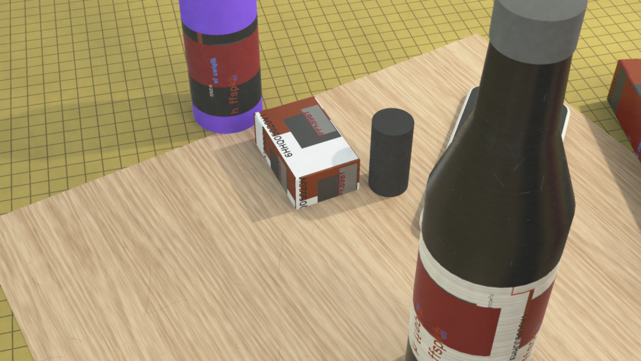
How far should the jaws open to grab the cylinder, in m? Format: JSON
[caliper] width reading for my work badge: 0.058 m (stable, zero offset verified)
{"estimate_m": 0.025}
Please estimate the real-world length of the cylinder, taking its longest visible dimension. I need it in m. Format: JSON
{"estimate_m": 0.057}
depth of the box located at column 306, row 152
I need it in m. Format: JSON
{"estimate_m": 0.534}
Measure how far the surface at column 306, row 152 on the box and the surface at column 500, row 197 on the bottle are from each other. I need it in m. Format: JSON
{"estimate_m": 0.226}
